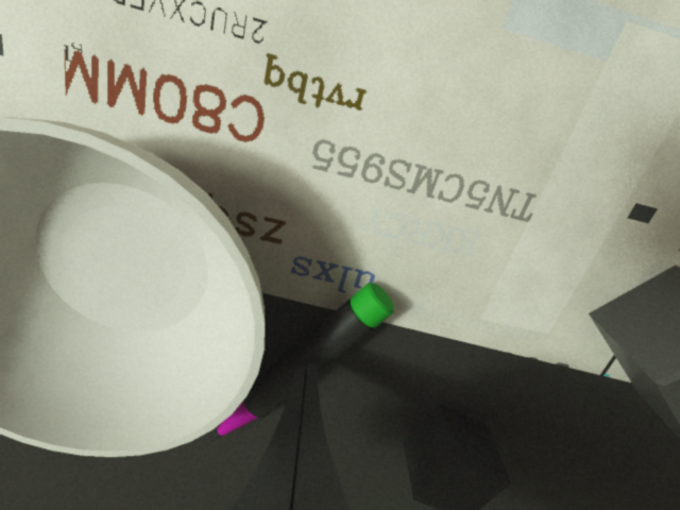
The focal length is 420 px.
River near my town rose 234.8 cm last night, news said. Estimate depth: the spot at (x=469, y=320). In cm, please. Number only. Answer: 17.9
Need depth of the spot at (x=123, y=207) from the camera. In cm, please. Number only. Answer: 14.9
